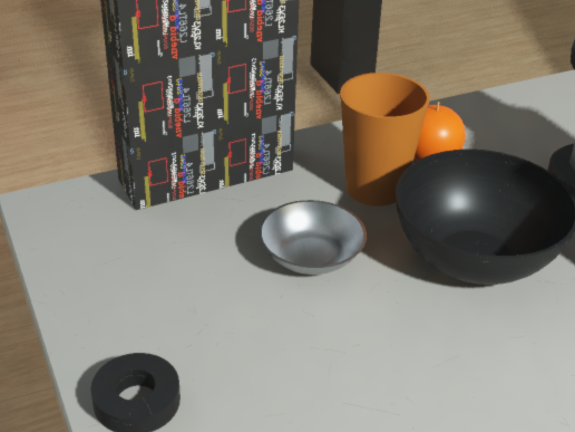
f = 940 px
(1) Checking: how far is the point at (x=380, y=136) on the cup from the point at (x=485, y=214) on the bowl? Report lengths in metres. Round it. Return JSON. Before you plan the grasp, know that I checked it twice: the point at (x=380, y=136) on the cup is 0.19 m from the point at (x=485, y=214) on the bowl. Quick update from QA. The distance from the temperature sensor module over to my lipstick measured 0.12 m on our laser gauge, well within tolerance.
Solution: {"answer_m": 0.19}
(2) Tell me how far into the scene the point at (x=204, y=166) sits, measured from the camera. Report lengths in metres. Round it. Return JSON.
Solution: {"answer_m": 1.33}
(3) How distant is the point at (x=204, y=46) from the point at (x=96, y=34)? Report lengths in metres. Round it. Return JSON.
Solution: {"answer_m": 3.3}
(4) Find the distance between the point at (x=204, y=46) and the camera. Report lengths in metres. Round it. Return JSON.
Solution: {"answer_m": 1.21}
